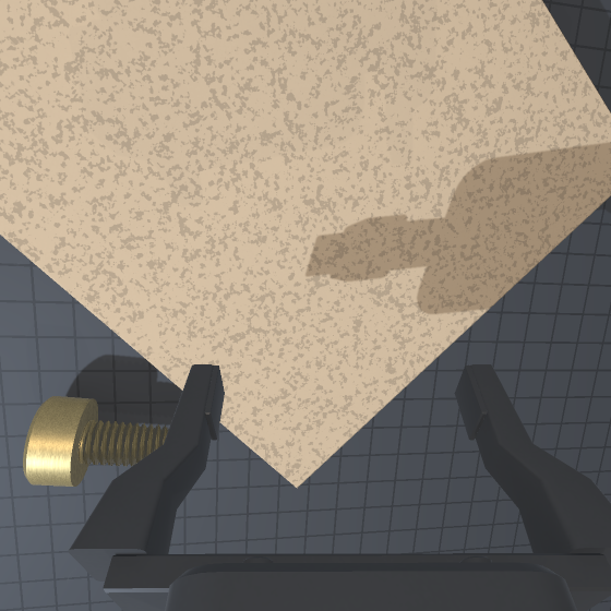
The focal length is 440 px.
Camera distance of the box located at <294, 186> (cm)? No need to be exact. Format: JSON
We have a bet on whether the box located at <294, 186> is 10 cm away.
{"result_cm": 15}
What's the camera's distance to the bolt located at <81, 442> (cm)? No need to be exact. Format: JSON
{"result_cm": 19}
